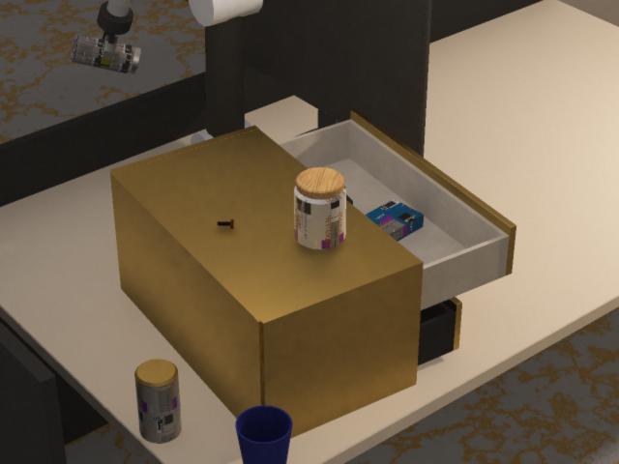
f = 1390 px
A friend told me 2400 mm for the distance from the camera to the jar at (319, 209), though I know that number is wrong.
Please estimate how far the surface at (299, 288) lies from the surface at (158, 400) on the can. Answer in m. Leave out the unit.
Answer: 0.27
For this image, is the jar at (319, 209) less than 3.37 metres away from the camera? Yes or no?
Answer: yes
